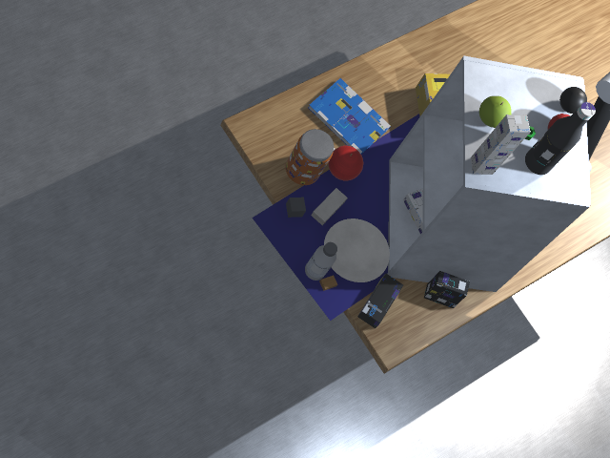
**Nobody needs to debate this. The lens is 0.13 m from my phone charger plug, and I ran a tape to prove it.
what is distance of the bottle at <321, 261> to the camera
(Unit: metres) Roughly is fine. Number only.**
2.9

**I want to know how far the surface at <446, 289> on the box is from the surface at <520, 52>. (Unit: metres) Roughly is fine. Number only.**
0.8

